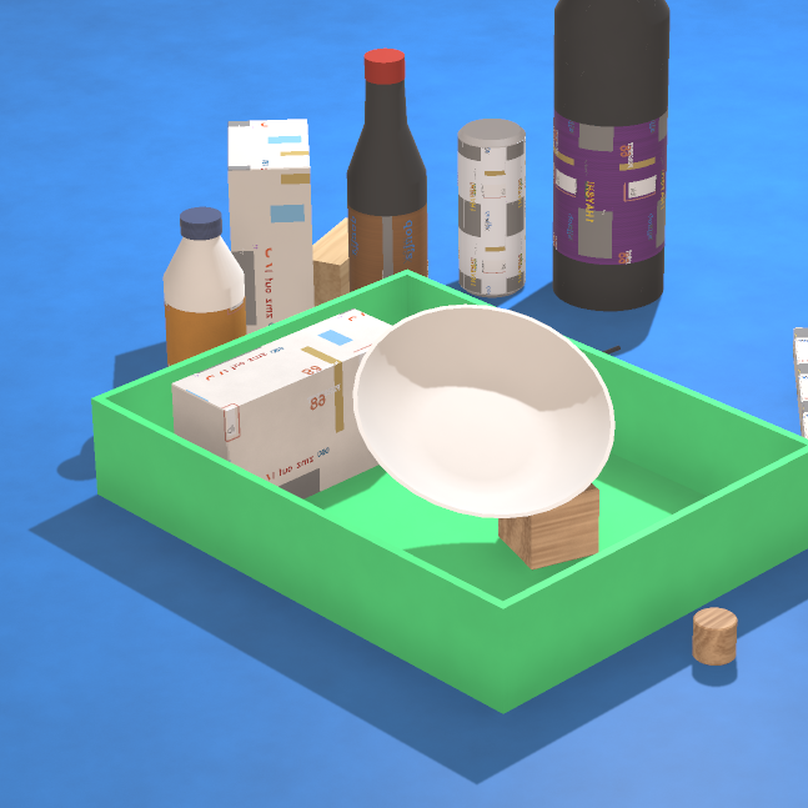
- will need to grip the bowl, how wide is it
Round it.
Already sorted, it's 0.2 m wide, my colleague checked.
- 0.2 m
